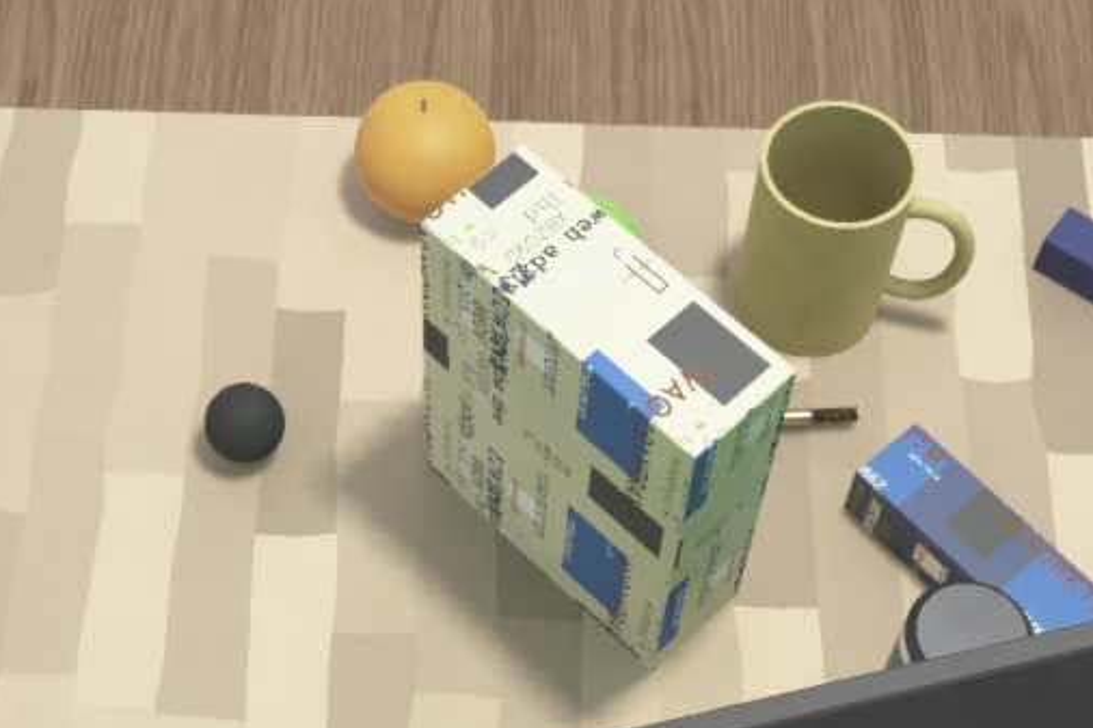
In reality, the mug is 110 mm wide.
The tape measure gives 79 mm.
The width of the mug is 79 mm.
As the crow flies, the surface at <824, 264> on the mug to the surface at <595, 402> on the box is 150 mm.
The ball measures 27 mm across.
